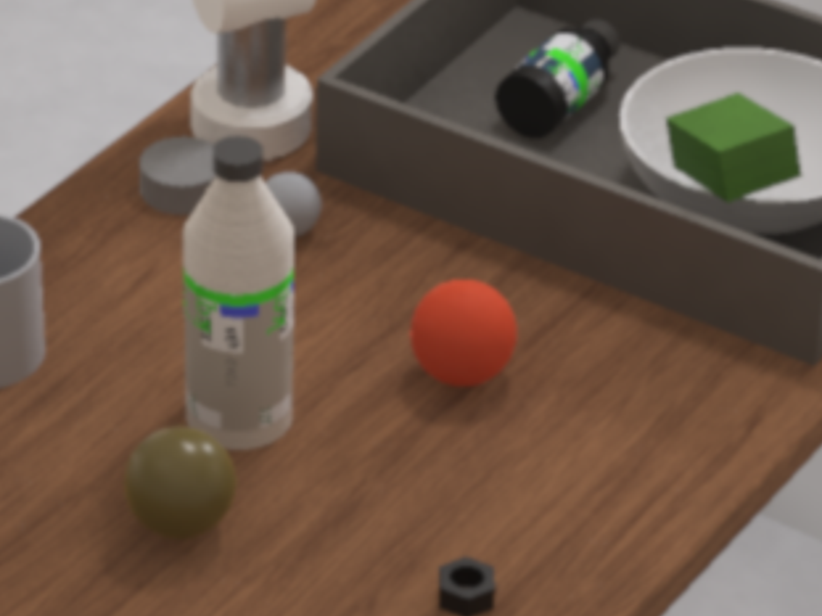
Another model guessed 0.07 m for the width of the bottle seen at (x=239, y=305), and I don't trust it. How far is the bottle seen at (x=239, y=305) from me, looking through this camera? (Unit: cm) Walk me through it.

Actual size ≈ 6.3 cm
Endpoints: (186, 292), (292, 292)
Apparent size = 292 - 186 = 106 px
Focal length ≈ 3430 px
Depth = focal length * actual size / apparent size = 3430 * 6.3 / 106 = 203.9 cm
